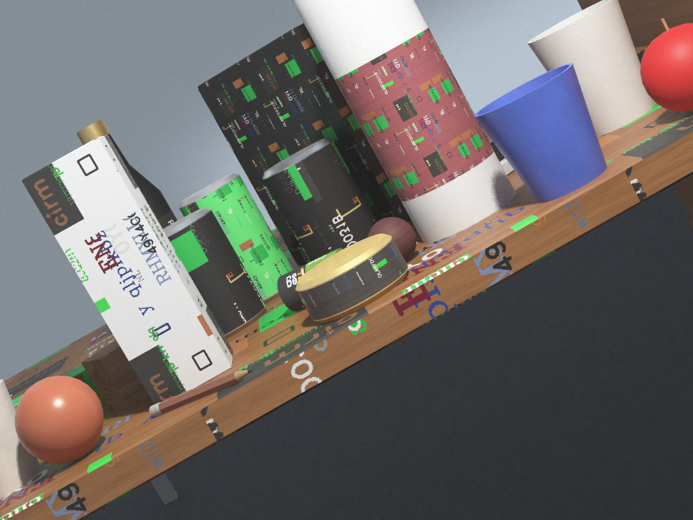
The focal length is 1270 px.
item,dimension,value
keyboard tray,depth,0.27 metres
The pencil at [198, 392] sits 0.94 metres from the camera.
